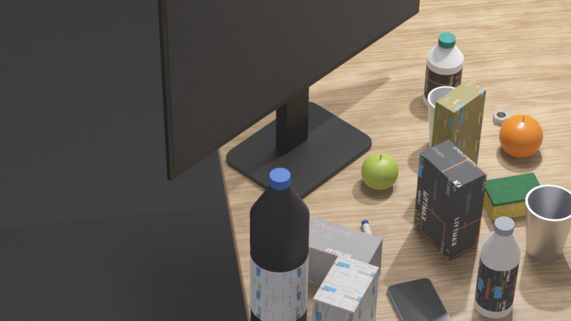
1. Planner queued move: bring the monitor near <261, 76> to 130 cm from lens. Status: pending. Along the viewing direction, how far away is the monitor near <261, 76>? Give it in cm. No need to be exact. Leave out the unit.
263
